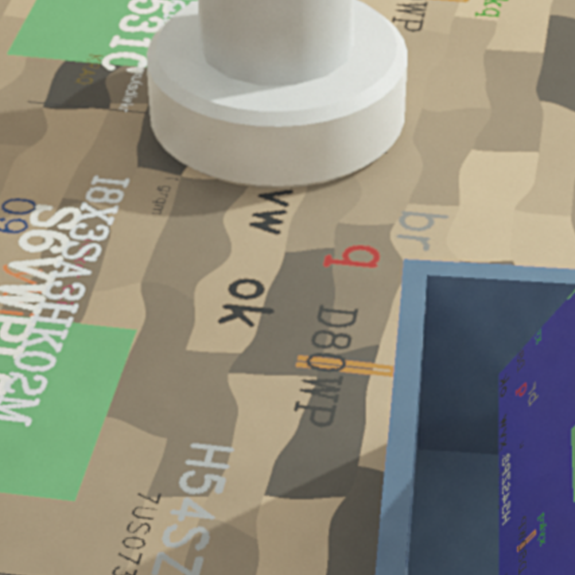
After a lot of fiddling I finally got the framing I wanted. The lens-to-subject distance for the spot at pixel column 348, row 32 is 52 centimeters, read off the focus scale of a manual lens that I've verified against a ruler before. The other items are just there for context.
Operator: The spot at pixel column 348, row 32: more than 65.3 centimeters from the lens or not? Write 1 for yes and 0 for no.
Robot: 0
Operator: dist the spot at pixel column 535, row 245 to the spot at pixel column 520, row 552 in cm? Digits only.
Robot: 19
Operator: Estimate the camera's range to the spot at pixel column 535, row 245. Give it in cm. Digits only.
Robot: 49.9
